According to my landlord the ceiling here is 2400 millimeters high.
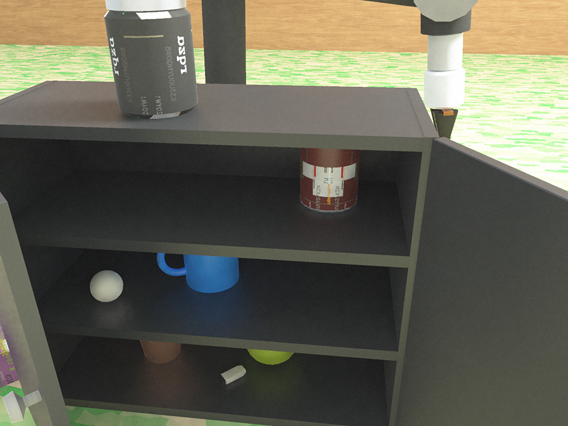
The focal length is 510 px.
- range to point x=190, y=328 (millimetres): 641
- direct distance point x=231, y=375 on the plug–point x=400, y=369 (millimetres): 253
